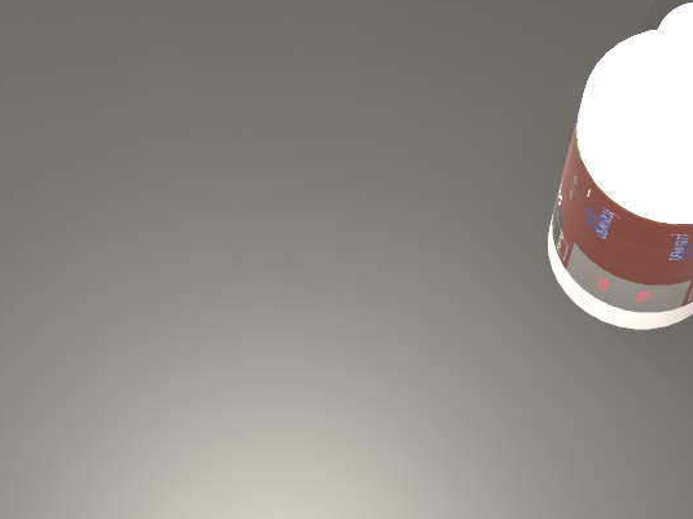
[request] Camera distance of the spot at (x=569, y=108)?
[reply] 81.7 centimeters.
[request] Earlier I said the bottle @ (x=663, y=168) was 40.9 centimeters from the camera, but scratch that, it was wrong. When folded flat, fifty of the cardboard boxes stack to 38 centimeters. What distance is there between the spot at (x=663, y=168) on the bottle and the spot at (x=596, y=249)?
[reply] 6.3 centimeters.
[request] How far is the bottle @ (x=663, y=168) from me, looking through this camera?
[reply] 68.3 centimeters.
